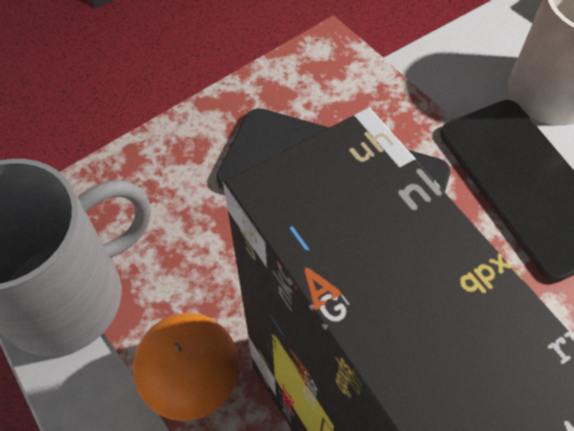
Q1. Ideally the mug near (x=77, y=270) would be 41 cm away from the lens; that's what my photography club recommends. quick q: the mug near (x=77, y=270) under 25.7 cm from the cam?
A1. no

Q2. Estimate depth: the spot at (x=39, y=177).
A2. 36.5 cm

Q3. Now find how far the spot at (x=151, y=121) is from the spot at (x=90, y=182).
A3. 6.9 cm

